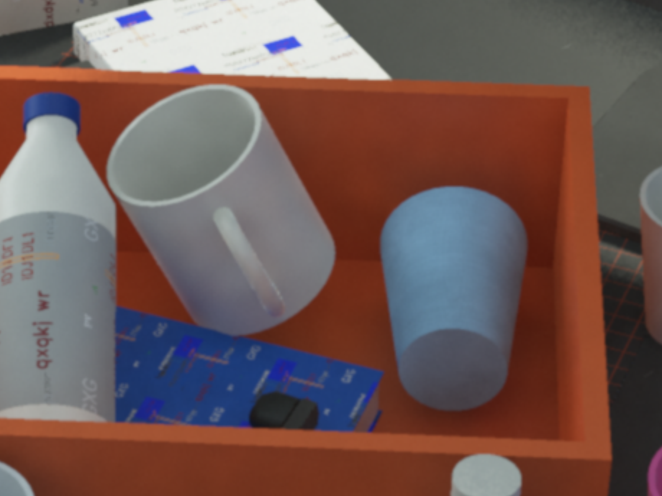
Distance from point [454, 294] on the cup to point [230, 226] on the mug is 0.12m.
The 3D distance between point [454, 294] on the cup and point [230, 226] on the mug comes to 0.12m.
